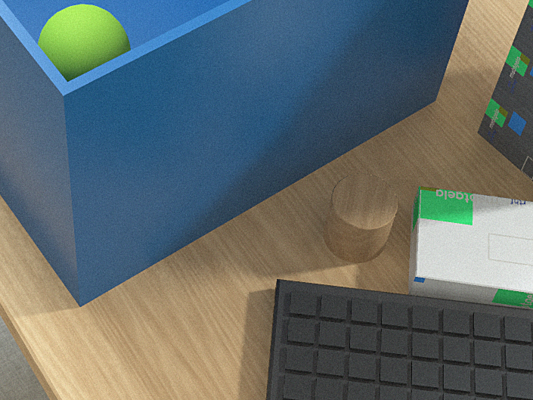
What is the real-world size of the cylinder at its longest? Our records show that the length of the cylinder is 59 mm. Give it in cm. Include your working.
Physical size = 5.9 cm (given)
Answer: 5.9 cm
